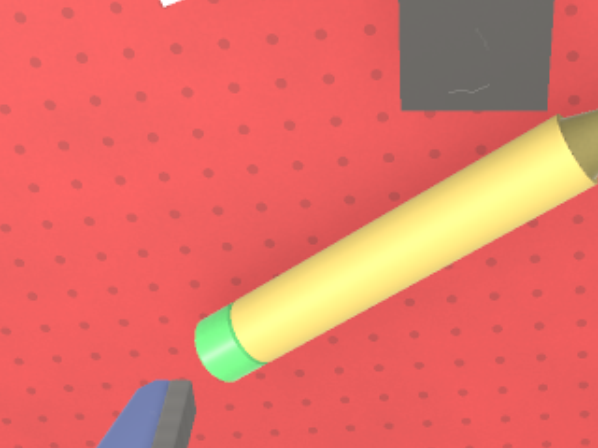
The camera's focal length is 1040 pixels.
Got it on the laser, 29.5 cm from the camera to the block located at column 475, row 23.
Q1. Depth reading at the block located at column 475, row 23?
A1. 29.5 cm.

